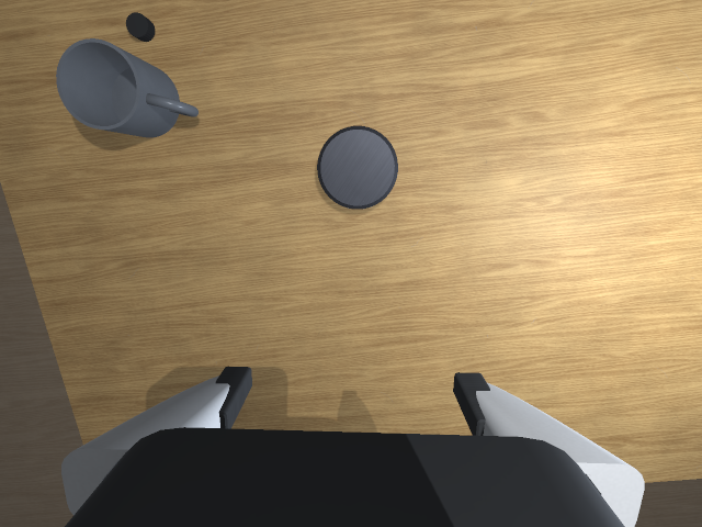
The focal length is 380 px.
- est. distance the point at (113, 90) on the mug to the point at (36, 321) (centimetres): 125.6
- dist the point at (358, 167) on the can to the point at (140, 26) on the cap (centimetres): 26.3
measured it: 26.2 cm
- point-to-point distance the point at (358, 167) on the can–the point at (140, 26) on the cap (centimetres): 26.2
